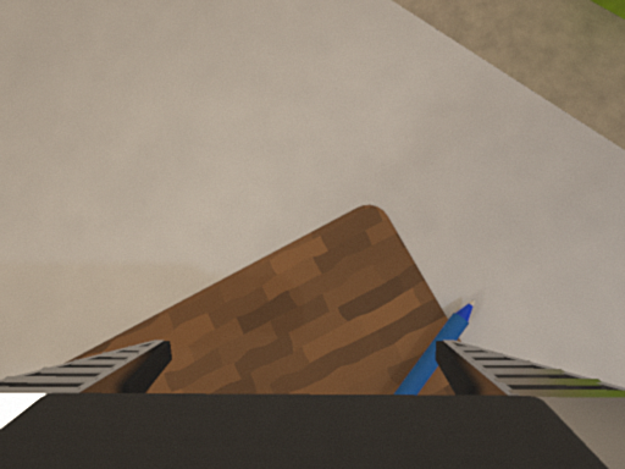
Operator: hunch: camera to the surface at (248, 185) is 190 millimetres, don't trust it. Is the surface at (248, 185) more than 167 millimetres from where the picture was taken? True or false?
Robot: True
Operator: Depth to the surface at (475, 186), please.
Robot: Roughly 195 millimetres
